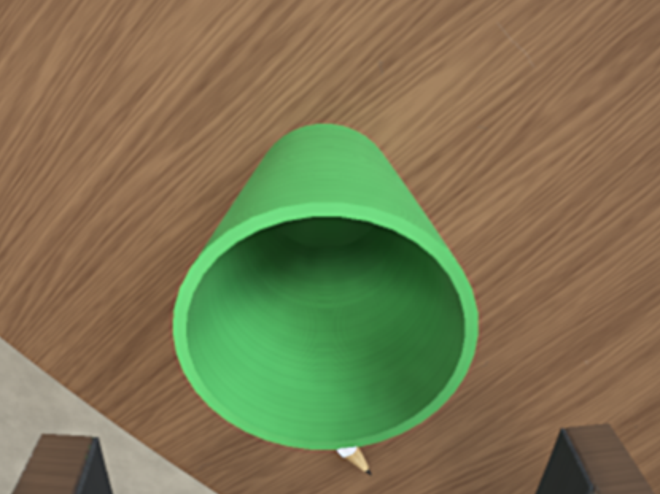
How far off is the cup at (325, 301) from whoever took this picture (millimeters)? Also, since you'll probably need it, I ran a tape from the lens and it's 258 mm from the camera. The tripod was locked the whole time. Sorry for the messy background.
258 mm
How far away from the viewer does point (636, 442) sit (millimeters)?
367 mm
